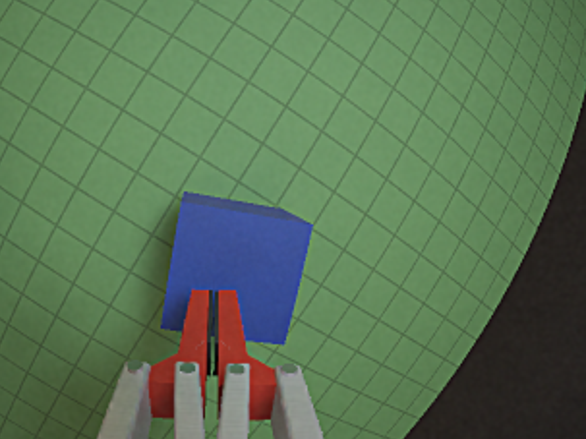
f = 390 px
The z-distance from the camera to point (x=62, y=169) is 0.189 meters.
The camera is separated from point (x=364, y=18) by 0.222 meters.
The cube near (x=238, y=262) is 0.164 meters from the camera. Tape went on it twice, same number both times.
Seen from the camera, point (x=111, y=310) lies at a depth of 0.207 meters.
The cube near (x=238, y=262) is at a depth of 0.164 meters.
